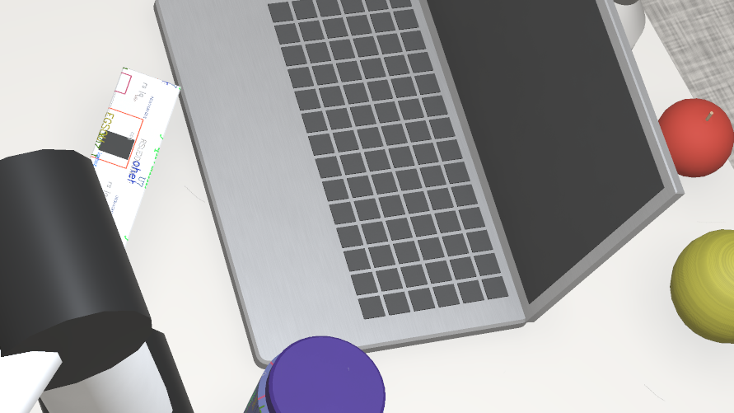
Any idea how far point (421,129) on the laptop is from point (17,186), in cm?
63 centimeters.

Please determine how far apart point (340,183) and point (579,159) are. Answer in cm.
18 centimeters.

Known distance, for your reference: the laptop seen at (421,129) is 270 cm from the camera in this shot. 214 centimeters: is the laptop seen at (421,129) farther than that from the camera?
Yes.

